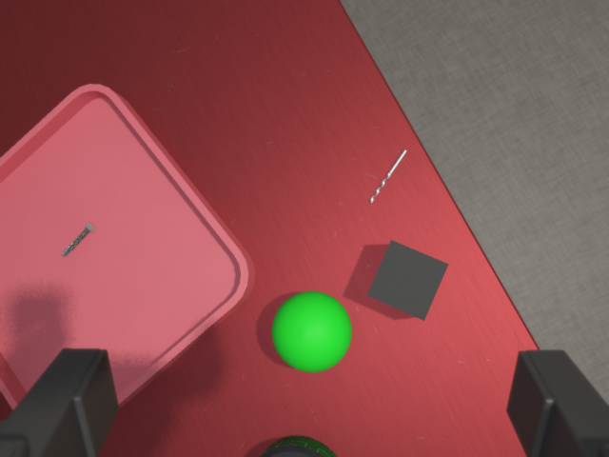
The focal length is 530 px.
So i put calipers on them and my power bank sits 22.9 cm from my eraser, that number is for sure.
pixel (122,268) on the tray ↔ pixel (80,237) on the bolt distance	5.1 cm
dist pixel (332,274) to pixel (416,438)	15.6 cm
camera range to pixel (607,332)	105.7 cm
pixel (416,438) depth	45.3 cm
